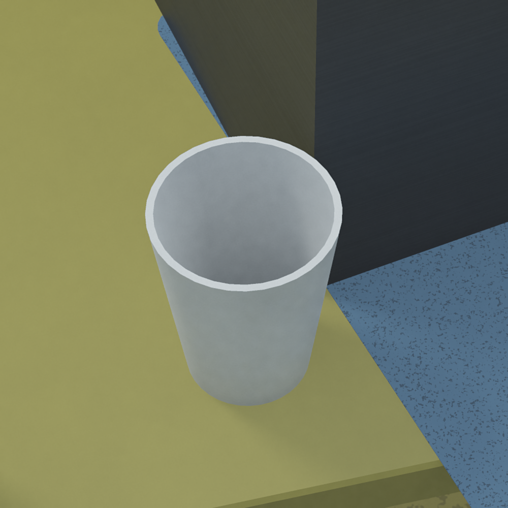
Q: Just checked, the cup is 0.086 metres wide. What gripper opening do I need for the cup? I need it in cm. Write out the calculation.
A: Actual span = 8.6 cm (given)
There's nothing to calculate: the width is 8.6 cm.
